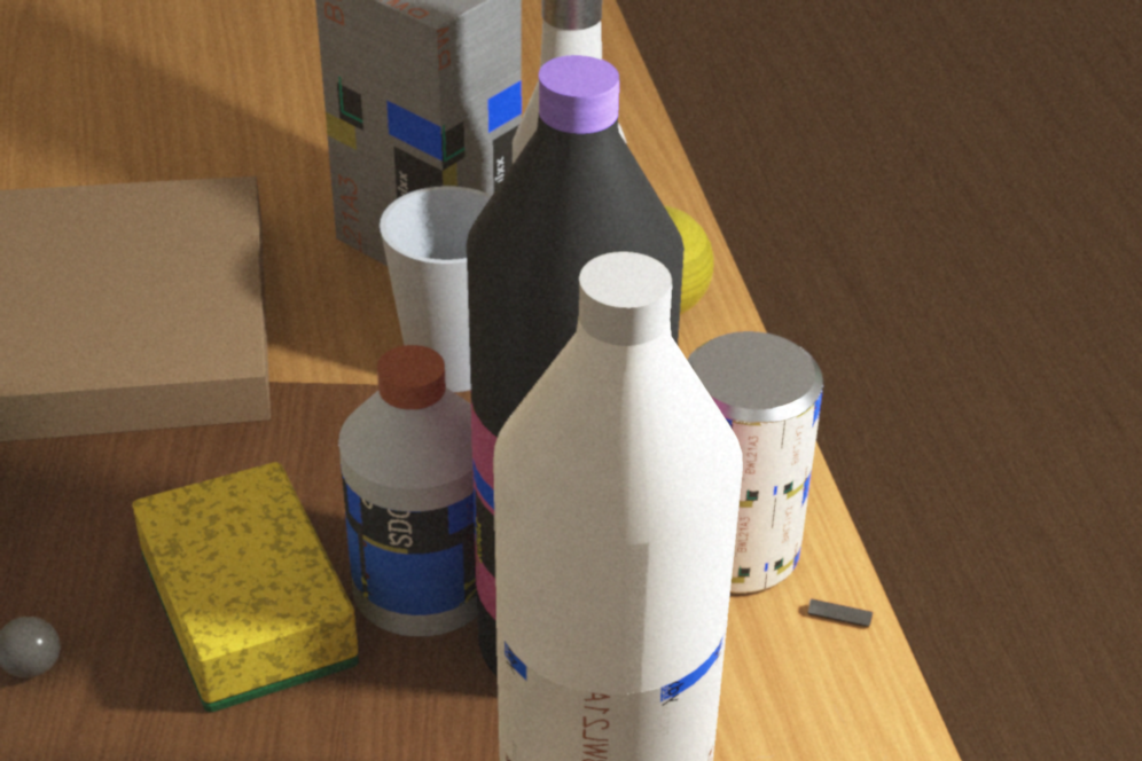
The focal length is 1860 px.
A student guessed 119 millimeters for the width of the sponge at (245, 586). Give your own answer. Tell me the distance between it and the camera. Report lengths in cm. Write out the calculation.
Real size: about 7.7 cm
Edges: (167, 614), (324, 551)
Size in pixels = sqrt((324 - 167)^2 + (614 - 551)^2) = 169 px
Distance = focal length * real size / size in pixels = 1860 * 7.7 / 169 = 84.7 cm
